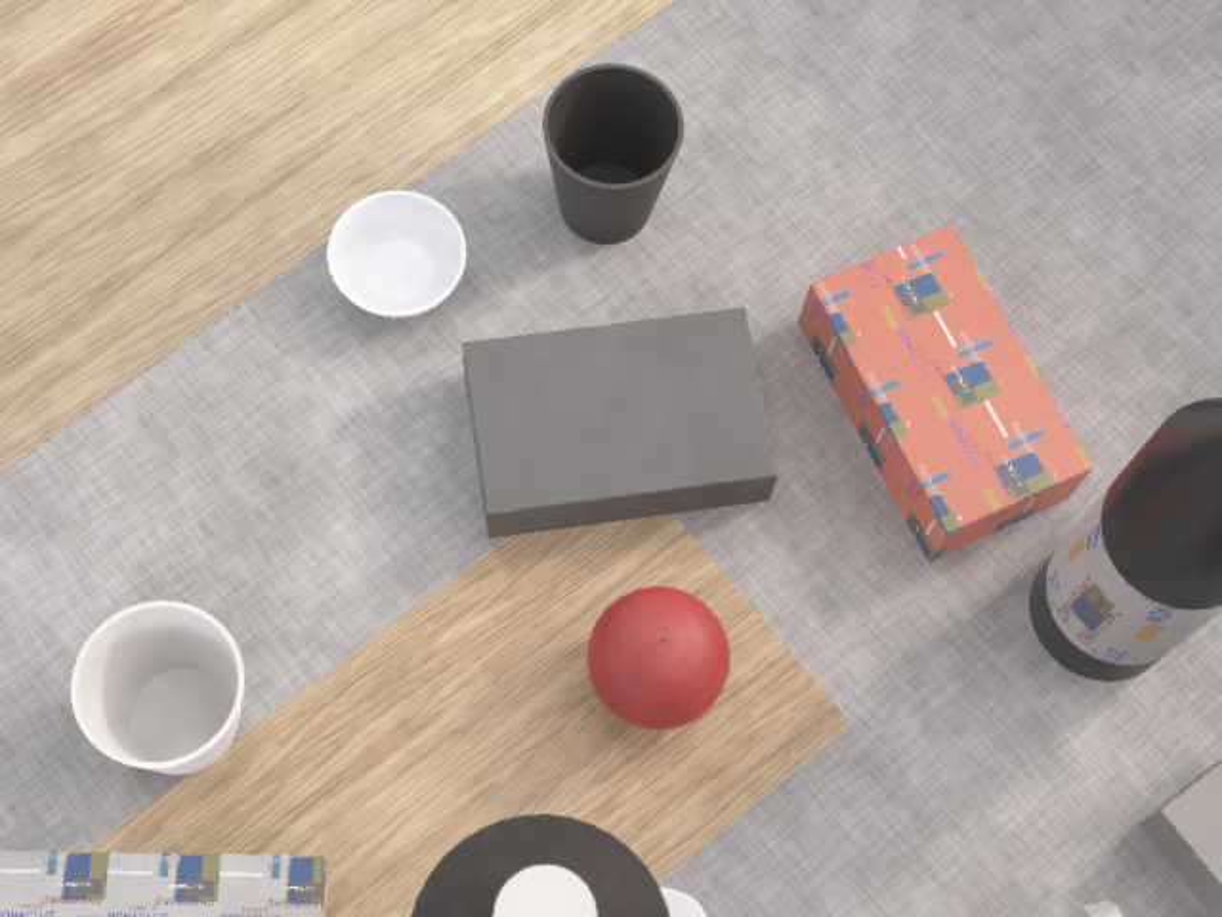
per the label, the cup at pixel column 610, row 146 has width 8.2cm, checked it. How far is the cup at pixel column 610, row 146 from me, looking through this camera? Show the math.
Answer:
Real span = 8.2 cm (from the question)
Opposite edges: (542, 122), (666, 178)
Span in the image = sqrt((666 - 542)^2 + (178 - 122)^2) = 136 px
Focal length ≈ 2030 px
Depth = focal length * real span / span in the image = 2030 * 8.2 / 136 = 122.4 cm
